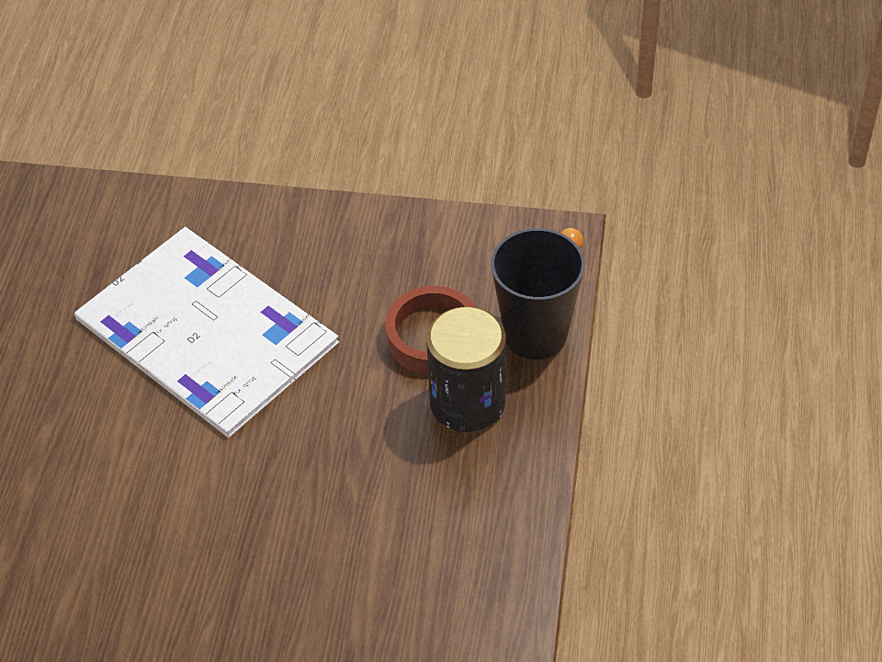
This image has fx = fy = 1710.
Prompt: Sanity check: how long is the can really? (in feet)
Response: 0.4

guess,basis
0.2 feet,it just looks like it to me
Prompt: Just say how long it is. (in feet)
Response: 0.4

